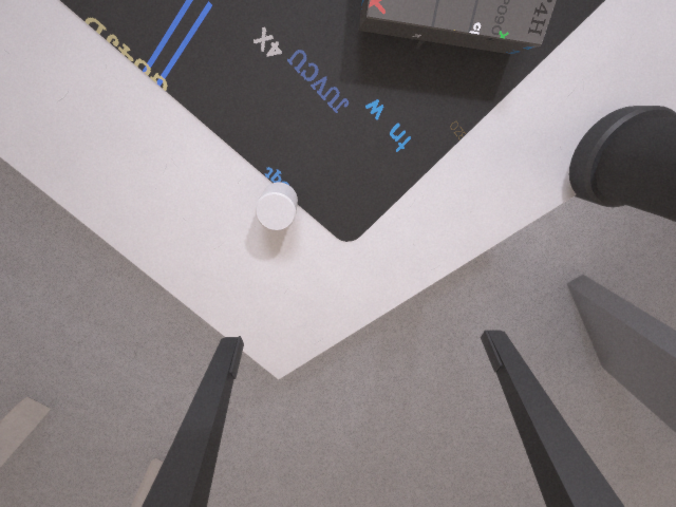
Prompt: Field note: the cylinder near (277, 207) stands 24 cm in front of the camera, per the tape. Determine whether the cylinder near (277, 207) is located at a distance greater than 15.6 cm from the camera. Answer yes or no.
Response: Yes.

